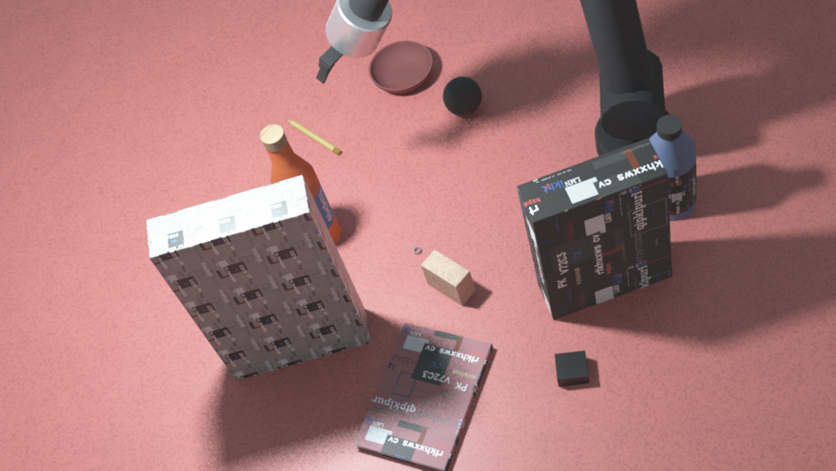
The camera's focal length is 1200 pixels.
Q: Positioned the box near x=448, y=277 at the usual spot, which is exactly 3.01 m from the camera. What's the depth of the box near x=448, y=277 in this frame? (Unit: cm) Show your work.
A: Depth = 301.0 cm (your figure)
Answer: 301.0 cm
